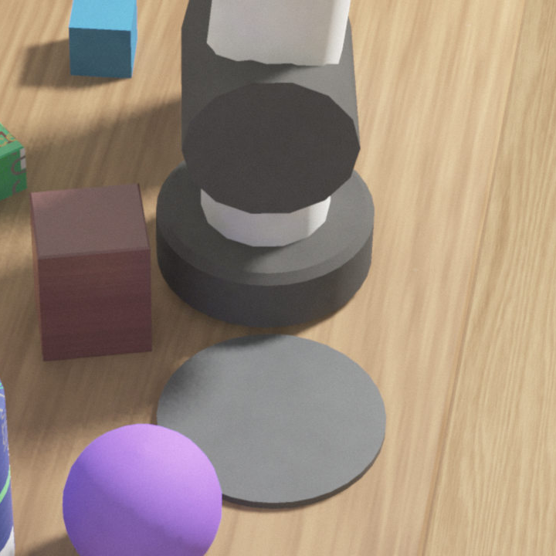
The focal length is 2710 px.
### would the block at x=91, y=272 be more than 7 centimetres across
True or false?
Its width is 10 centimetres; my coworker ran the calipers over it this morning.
True

